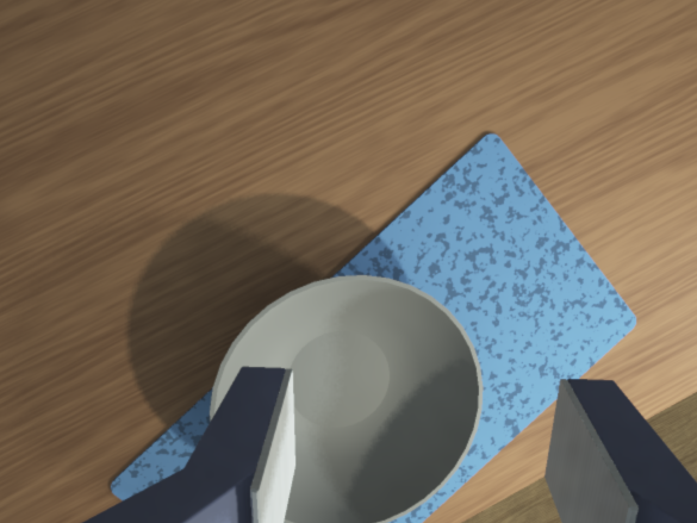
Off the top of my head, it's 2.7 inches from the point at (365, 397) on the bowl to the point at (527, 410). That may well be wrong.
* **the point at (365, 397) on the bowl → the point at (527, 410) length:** 5.5 inches.
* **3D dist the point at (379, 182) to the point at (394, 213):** 1 inch.
